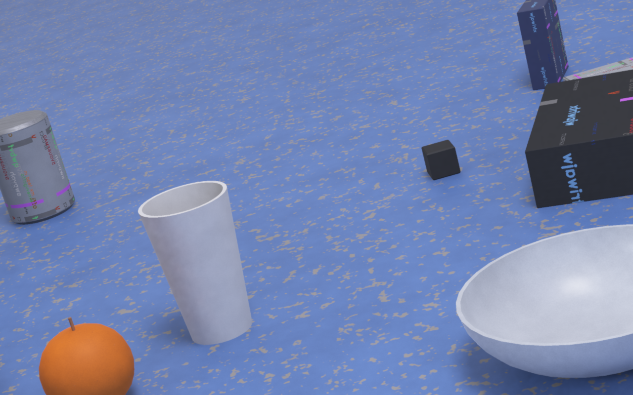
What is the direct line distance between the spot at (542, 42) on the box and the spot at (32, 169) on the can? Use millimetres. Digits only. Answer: 567
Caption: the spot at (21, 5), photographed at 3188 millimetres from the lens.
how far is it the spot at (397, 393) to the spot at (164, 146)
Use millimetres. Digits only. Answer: 811
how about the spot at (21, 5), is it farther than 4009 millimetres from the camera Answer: no
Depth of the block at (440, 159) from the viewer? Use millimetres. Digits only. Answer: 1289
